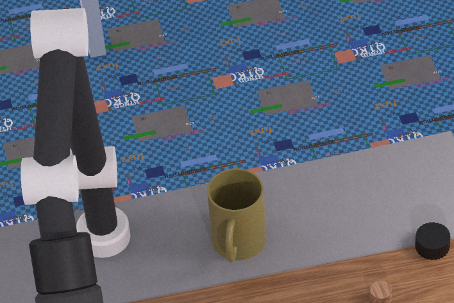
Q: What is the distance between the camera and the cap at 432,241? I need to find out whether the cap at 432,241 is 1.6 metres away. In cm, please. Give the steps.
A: Physical span ~ 4.8 cm
Opposite edges: (416, 239), (450, 242)
Span in pixels = sqrt((450 - 416)**2 + (242 - 239)**2) = 34 px
Focal length ~ 1700 px
Distance = focal length * physical span / span in pixels = 1700 * 4.8 / 34 = 240.0 cm
